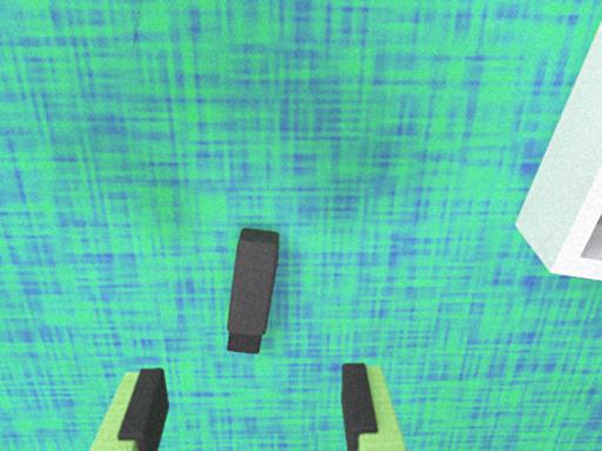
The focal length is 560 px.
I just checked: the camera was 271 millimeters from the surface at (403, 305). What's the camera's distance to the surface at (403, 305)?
The depth is 271 millimeters.
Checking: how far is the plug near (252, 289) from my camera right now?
That's 248 millimeters.
